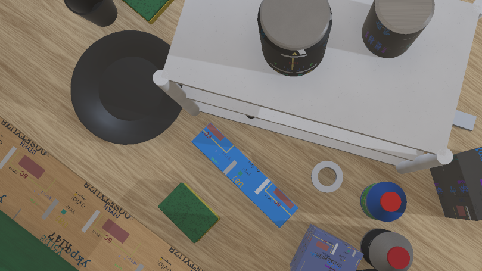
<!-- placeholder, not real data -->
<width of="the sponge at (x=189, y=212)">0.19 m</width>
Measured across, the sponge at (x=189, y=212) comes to 0.059 m.
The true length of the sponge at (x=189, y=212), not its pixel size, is 0.088 m.
